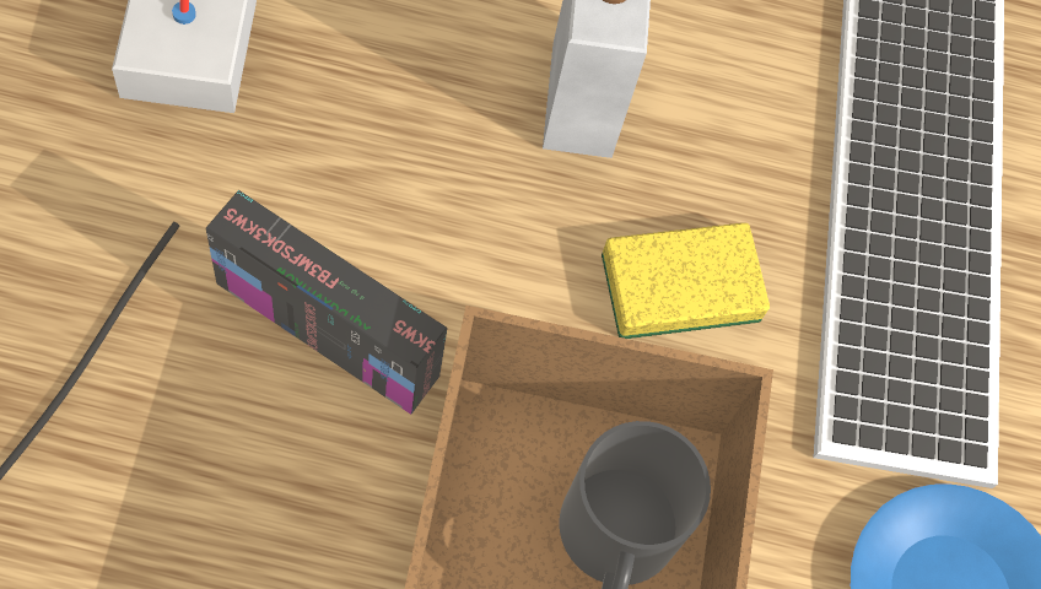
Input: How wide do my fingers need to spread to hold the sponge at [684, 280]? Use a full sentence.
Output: Measured across, the sponge at [684, 280] comes to 74 millimeters.
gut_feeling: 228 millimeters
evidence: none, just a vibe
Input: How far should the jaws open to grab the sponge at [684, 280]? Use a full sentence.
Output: Edge to edge, the sponge at [684, 280] spans 74 millimeters.
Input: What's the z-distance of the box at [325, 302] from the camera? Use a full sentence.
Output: The range from the camera to the box at [325, 302] is 979 millimeters.
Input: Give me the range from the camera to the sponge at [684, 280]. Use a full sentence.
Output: Along the camera's viewing axis, the sponge at [684, 280] is 1086 millimeters out.
